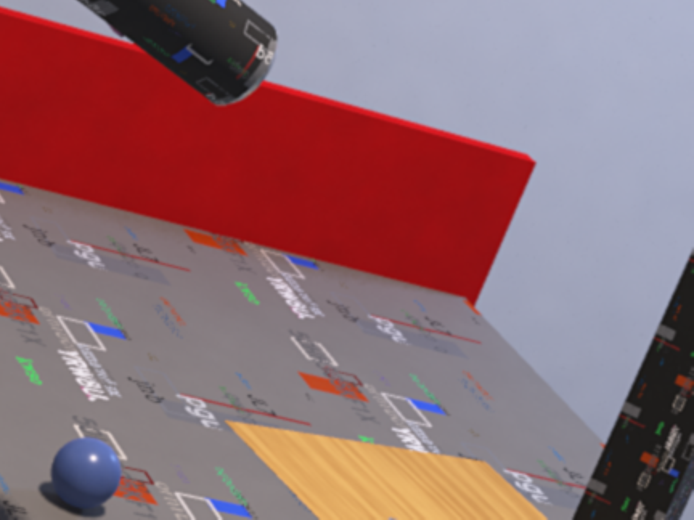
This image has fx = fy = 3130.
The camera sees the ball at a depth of 1.88 m.
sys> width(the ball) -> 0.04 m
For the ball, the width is 0.04 m.
